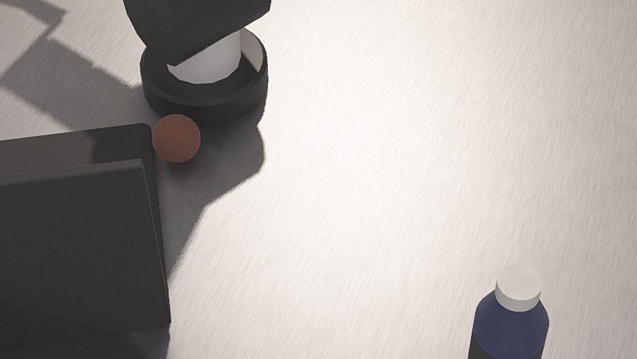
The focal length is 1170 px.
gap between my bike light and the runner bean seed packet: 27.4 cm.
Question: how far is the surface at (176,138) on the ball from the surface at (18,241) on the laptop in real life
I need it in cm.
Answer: Roughly 24.3cm

